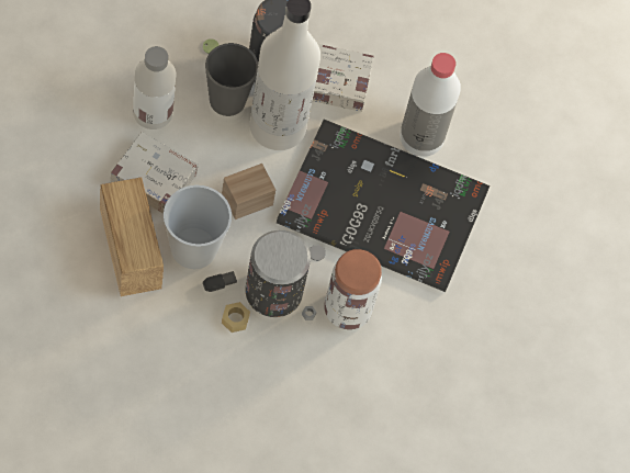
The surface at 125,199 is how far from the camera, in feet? 9
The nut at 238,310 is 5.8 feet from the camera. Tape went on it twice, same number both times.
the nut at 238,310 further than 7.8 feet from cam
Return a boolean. False
